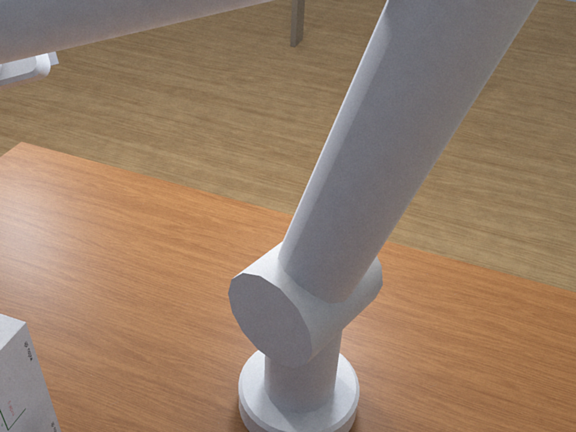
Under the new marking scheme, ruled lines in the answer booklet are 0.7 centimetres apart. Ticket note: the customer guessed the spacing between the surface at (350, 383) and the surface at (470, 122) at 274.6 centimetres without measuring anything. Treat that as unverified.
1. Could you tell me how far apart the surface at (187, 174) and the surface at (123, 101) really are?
68 centimetres
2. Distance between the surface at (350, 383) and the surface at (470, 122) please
245.2 centimetres
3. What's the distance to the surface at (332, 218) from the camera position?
45.9 centimetres
